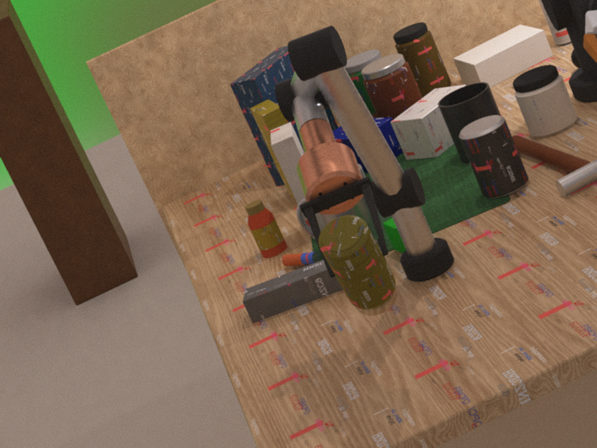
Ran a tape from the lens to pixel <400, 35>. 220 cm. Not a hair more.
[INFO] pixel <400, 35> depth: 220 cm.
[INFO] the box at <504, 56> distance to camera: 215 cm.
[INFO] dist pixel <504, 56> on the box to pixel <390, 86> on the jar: 18 cm.
